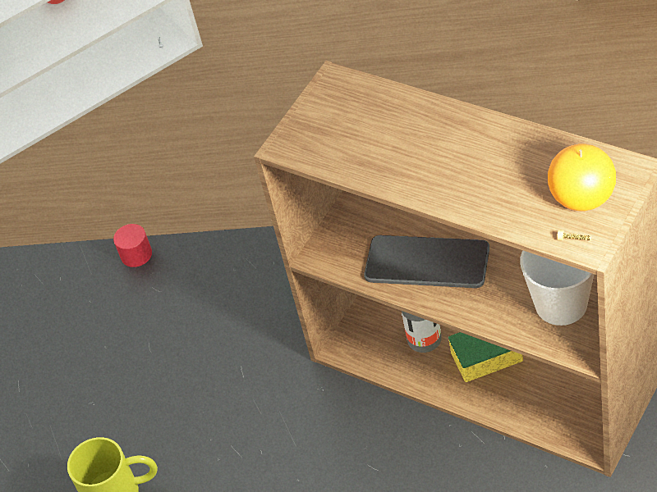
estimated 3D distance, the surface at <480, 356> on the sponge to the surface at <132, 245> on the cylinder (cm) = 57
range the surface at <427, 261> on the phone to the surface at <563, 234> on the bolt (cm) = 31
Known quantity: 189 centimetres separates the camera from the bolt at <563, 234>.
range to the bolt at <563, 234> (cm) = 189
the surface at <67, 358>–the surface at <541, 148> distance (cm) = 89
